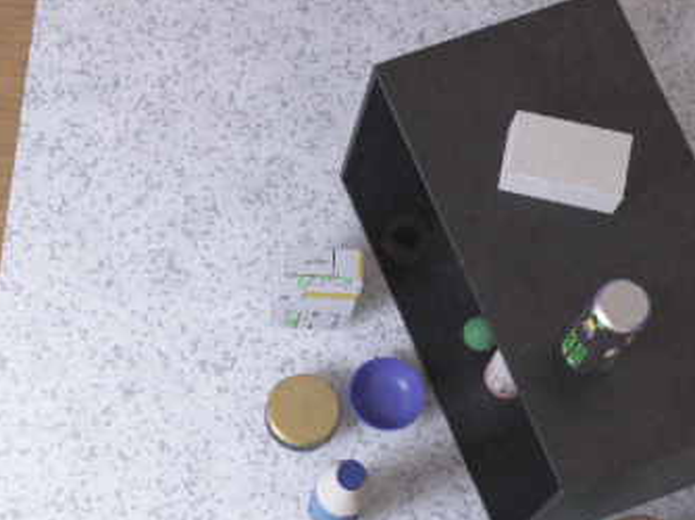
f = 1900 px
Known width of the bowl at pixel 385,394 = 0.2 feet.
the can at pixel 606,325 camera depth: 4.1 feet
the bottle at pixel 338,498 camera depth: 4.7 feet
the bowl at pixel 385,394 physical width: 0.2 feet
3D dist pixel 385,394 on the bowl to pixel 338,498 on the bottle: 0.5 feet
